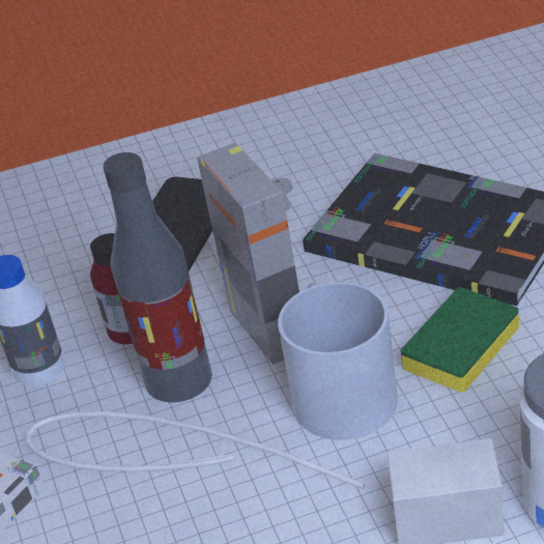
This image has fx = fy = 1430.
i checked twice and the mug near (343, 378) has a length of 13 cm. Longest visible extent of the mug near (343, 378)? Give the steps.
Real span: about 13.0 cm (given)
Answer: 13.0 cm
